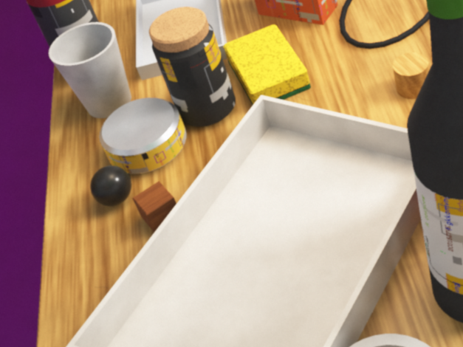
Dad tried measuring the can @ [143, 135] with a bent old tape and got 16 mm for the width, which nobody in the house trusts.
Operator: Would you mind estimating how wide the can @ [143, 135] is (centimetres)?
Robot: 8.3
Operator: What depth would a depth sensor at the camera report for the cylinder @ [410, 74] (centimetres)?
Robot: 84.1
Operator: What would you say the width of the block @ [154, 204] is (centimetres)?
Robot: 3.3
